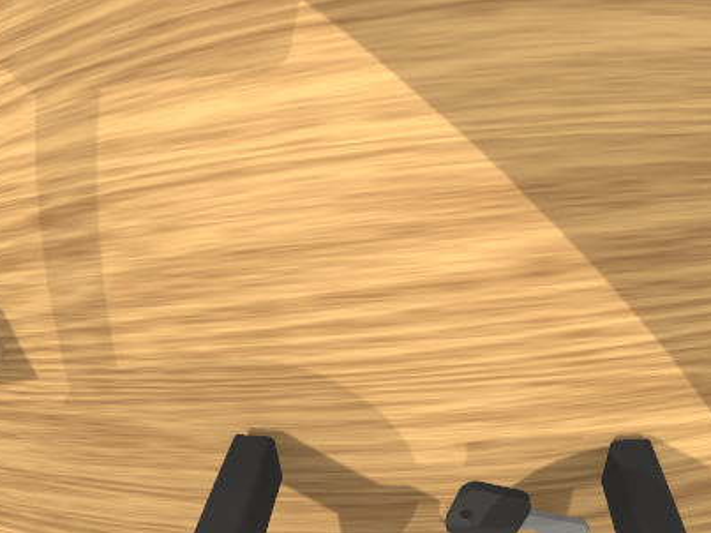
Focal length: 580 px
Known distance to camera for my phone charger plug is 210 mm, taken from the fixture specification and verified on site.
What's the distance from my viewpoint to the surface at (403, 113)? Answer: roughly 109 mm
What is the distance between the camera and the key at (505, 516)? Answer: roughly 146 mm
